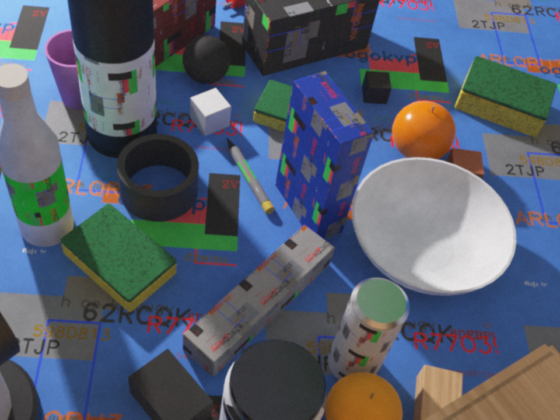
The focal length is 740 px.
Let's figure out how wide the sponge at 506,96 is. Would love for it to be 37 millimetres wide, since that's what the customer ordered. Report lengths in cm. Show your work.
Distance: about 96.7 cm
Edge pixels: (465, 81), (548, 111)
Apparent span = sqrt((548 - 465)^2 + (111 - 81)^2) = 88 px
Physical span = distance * apparent span / focal length = 96.7 * 88 / 740 = 11.5 cm
